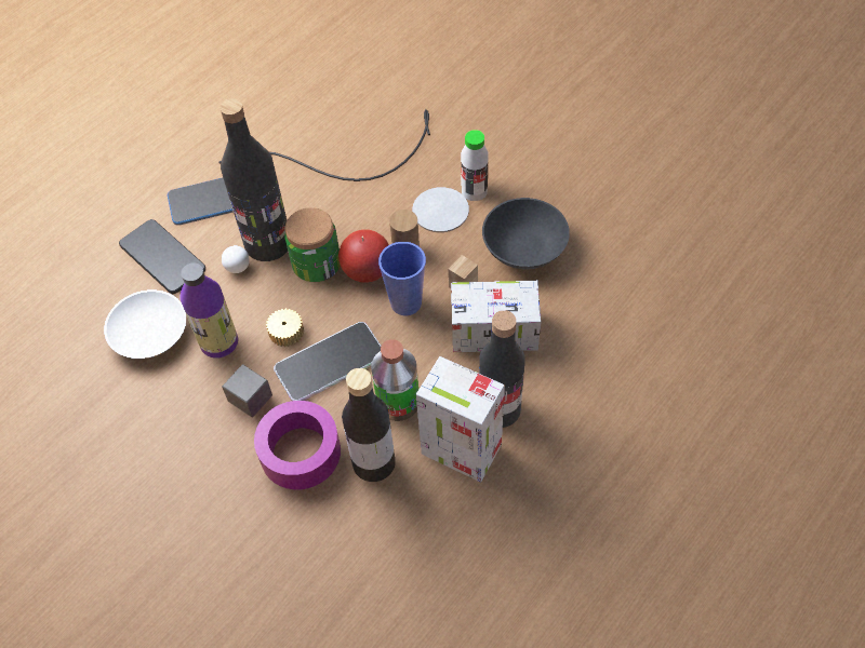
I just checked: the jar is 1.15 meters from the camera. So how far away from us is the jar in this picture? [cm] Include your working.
Depth ≈ 115.0 cm (from the question)
There's nothing to calculate: the depth is 115.0 cm.
